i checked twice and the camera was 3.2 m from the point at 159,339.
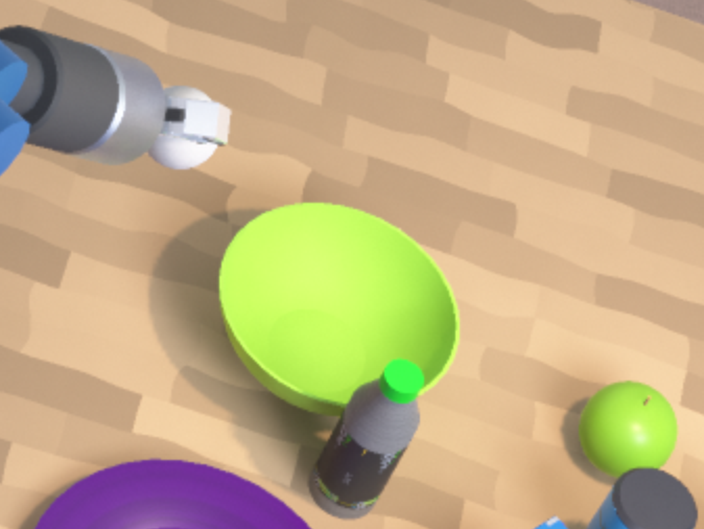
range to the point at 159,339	3.2 m
